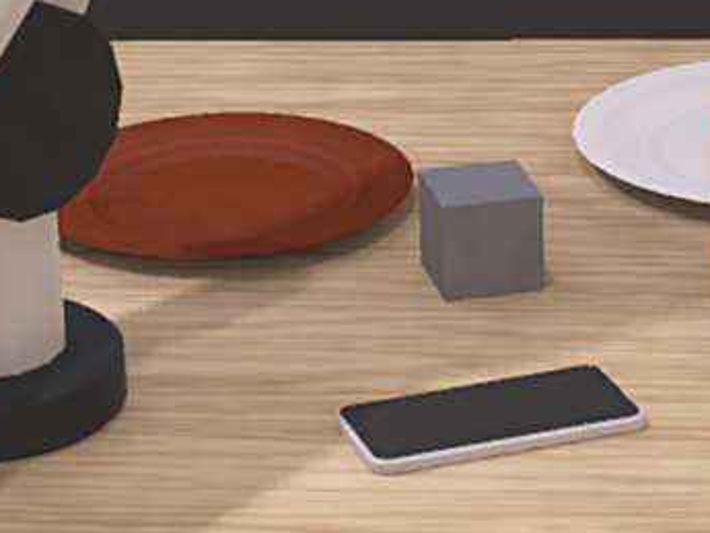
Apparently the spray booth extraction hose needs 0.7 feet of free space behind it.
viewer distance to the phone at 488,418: 5.9 feet
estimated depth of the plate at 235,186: 6.9 feet
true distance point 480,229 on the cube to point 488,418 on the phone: 0.6 feet
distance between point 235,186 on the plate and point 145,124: 0.3 feet
